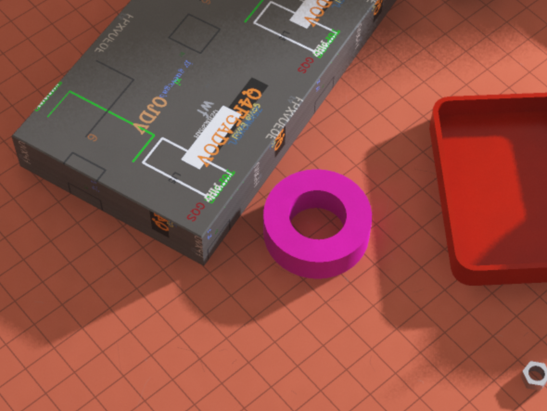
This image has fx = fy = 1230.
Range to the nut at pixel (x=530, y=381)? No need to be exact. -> approximately 64 cm
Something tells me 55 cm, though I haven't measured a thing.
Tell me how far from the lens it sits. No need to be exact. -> approximately 64 cm
